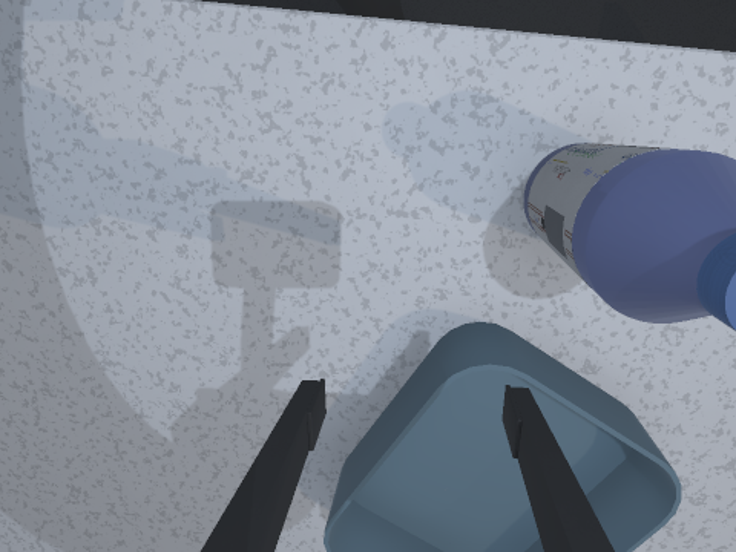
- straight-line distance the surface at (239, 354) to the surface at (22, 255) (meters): 0.175
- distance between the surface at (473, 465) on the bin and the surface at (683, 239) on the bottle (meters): 0.274
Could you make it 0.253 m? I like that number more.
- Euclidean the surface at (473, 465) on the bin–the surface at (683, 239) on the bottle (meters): 0.274
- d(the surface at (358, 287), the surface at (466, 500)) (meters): 0.21
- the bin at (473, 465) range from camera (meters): 0.339
